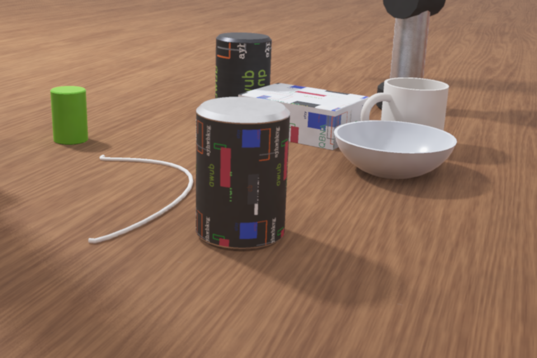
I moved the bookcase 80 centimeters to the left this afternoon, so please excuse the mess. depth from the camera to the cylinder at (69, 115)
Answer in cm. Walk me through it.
Real span ≈ 3.8 cm
Edge pixels: (52, 116), (86, 114)
Span in the image = √((86 - 52)² + (116 - 114)²) = 34 px
Focal length ≈ 720 px
Distance = focal length × real span / span in the image = 720 × 3.8 / 34 = 80.5 cm
